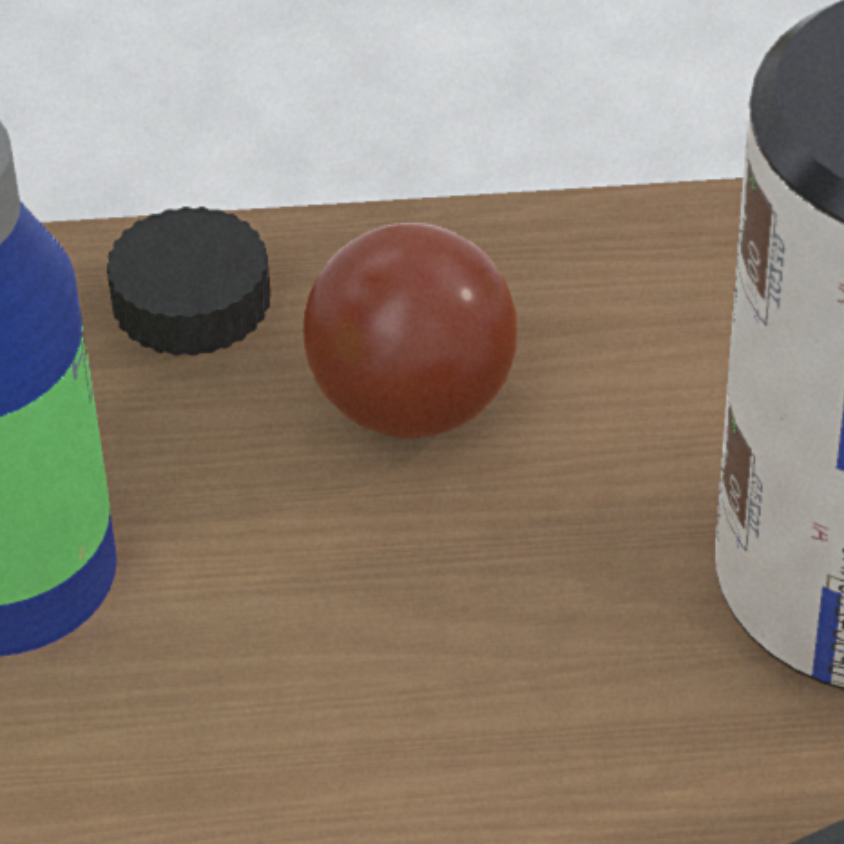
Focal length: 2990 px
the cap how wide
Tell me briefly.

Measured across, the cap comes to 3.3 cm.

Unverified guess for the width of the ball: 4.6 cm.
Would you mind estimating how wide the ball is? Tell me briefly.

In reality, the ball is 4.2 cm wide.

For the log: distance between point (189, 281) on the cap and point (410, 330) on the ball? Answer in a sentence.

In the real scene, point (189, 281) on the cap and point (410, 330) on the ball are separated by 6.7 cm, point to point.

